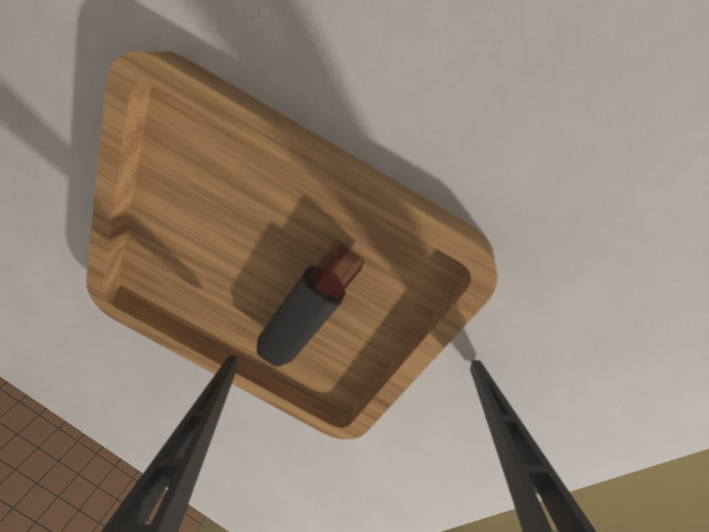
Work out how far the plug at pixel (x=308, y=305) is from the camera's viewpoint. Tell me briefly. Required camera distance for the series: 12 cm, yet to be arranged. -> Depth: 12.6 cm.
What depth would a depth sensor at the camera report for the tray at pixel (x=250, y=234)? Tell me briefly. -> Roughly 13.4 cm from the viewpoint.
